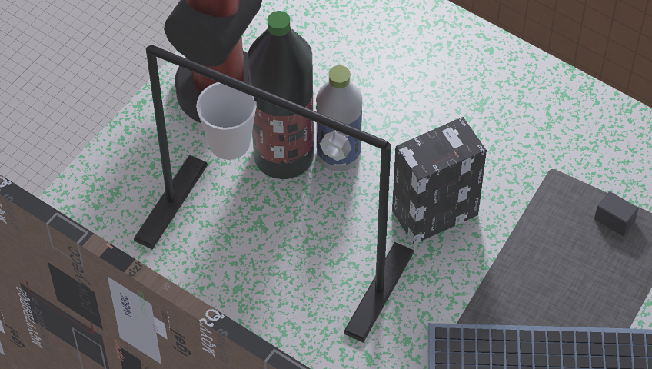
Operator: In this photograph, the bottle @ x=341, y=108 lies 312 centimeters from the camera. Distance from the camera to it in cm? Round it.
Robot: 312 centimeters
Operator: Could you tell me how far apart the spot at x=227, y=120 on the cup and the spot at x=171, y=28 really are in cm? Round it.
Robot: 32 centimeters
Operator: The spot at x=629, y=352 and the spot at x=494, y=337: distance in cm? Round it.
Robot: 23 centimeters
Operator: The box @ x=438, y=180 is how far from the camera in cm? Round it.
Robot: 304 centimeters
